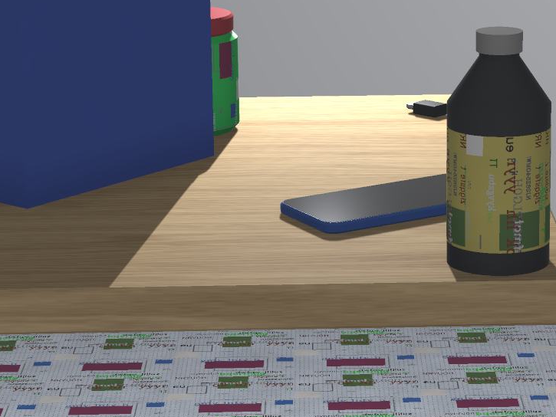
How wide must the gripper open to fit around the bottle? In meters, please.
Around 0.07 m
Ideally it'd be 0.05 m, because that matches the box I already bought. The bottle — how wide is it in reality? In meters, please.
Around 0.07 m
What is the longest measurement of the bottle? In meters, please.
Around 0.16 m
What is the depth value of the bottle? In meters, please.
Around 1.31 m
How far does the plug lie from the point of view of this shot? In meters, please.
Around 1.77 m
